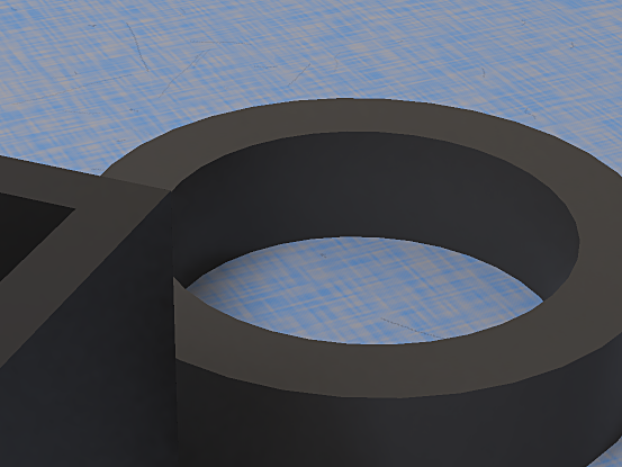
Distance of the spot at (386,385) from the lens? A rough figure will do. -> 29 centimeters
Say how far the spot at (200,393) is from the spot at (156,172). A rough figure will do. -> 7 centimeters
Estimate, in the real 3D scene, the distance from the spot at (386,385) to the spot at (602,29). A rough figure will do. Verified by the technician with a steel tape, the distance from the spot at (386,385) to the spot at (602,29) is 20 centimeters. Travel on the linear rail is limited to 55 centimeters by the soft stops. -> 20 centimeters
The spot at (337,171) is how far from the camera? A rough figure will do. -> 36 centimeters
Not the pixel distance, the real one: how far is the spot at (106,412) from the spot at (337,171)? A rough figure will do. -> 14 centimeters
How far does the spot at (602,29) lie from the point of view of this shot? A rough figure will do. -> 46 centimeters
